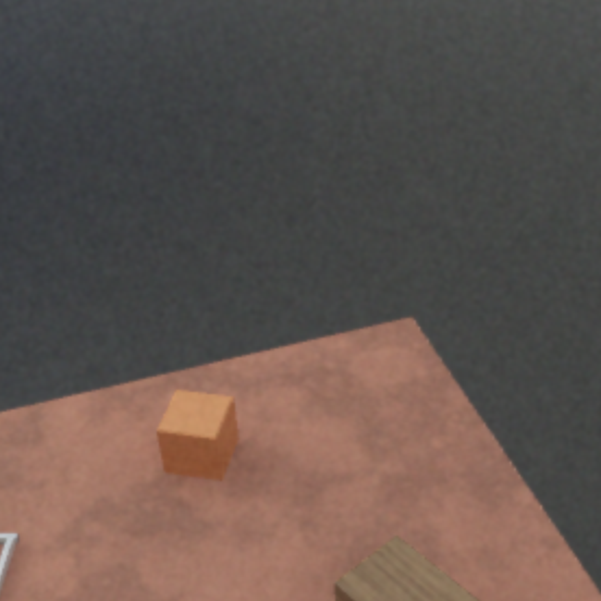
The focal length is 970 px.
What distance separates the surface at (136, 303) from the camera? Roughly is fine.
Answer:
2.1 metres
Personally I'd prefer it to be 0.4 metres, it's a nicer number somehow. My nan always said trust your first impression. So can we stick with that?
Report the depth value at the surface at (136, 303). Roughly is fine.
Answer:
2.1 metres
